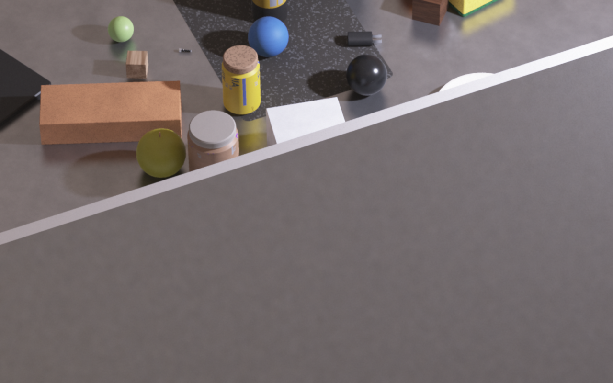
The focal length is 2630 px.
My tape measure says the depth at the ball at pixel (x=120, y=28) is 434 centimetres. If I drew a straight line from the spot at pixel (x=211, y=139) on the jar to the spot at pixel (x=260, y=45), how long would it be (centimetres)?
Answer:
30
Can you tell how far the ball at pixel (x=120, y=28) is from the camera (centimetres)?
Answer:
434
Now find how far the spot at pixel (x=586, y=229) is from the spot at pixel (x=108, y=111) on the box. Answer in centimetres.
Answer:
79
